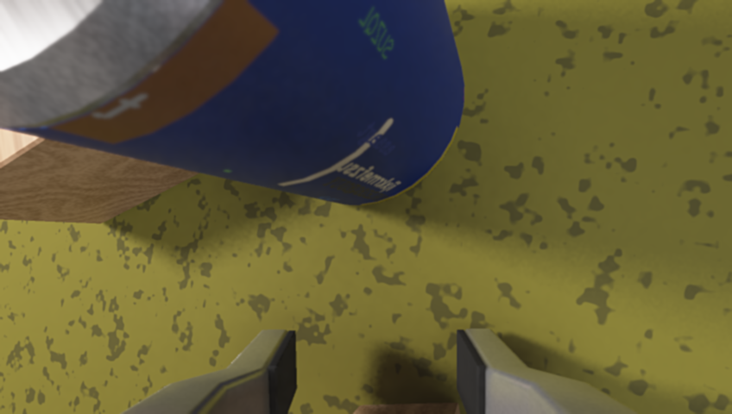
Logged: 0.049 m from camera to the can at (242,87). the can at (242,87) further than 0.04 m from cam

yes

